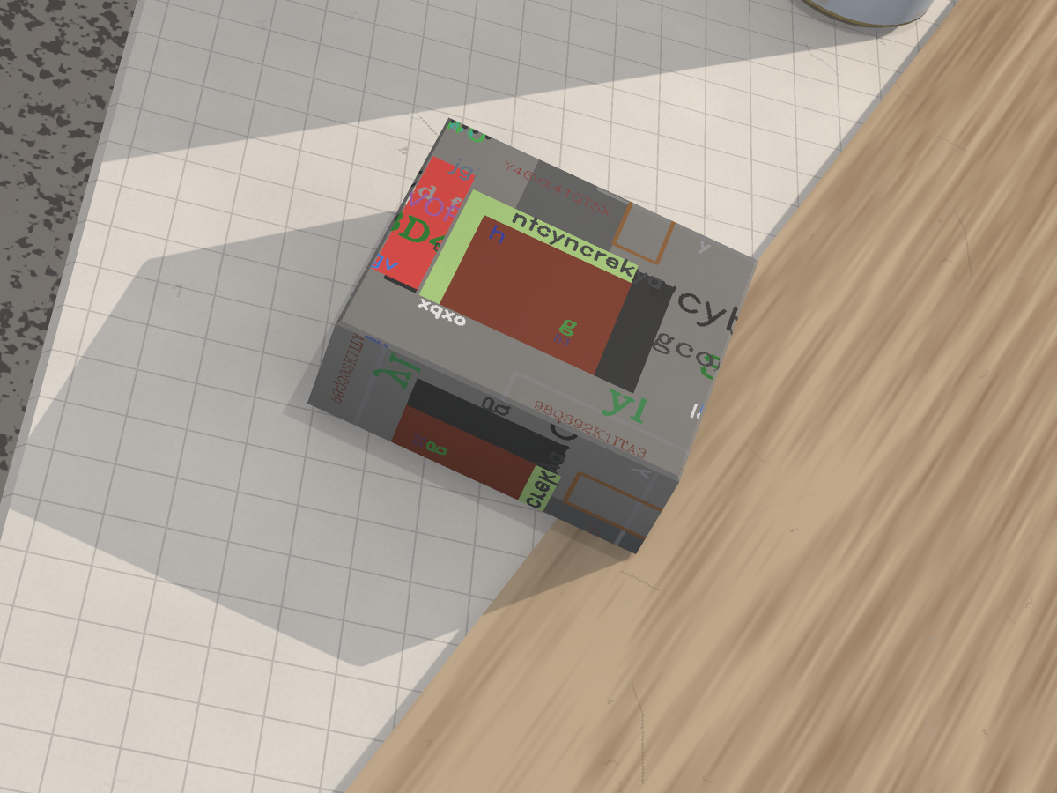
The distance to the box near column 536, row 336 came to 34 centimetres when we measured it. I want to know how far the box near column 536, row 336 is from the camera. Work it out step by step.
Distance = 34.0 cm, as given
So the depth is 34.0 cm.
